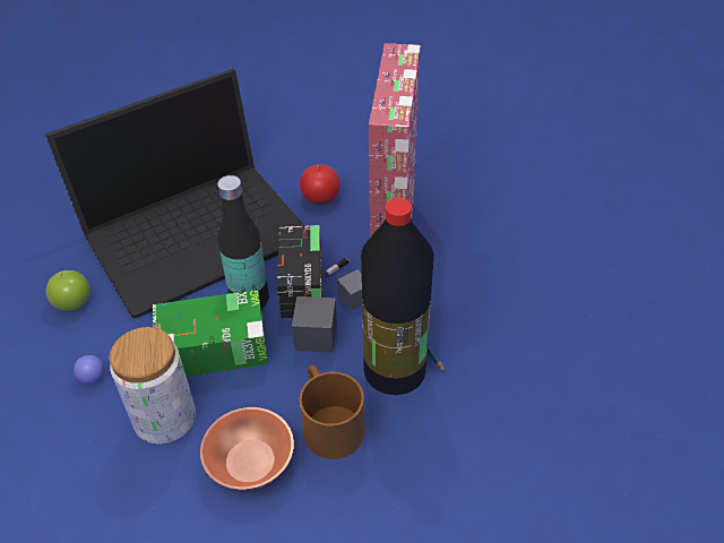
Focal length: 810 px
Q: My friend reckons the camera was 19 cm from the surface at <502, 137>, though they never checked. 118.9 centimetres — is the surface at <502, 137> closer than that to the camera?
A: Nope.
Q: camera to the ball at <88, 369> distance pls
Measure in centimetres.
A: 111.5
